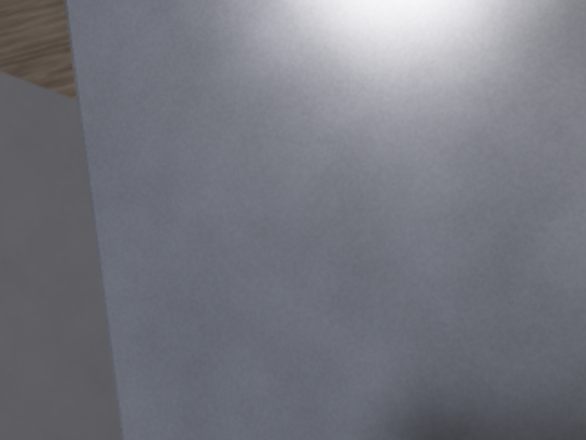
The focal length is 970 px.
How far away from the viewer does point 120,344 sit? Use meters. 0.226 m
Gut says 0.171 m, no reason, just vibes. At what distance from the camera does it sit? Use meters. 0.226 m
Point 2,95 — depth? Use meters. 0.748 m
